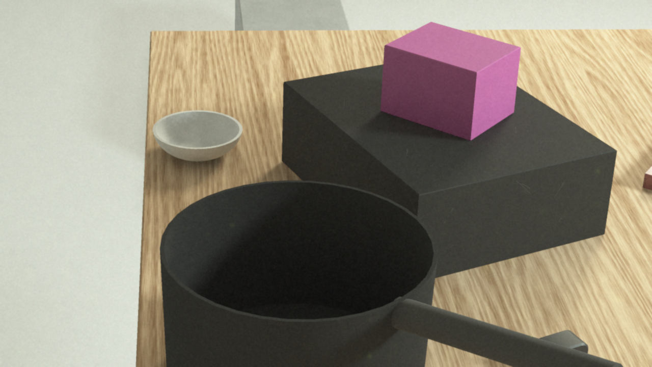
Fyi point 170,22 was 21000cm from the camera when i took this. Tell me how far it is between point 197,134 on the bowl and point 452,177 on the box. It comes to 34cm.
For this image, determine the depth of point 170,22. Roughly 396.2cm. The 21000cm figure must have the wrong number or unit.
